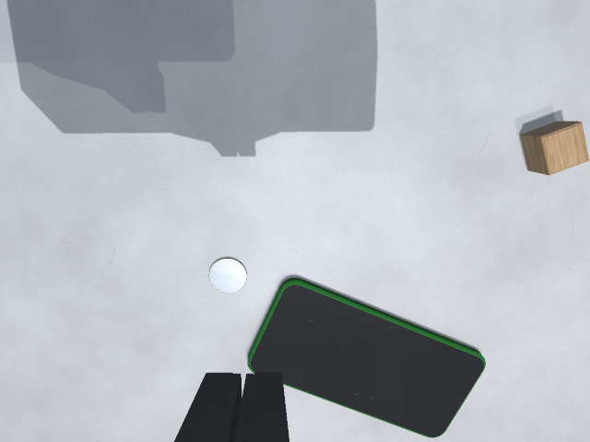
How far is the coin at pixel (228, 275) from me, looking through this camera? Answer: About 25.6 cm
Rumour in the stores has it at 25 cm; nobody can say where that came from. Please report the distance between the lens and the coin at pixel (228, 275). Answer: About 25.6 cm
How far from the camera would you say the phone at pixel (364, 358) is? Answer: About 26.7 cm
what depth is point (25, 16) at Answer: About 21.8 cm
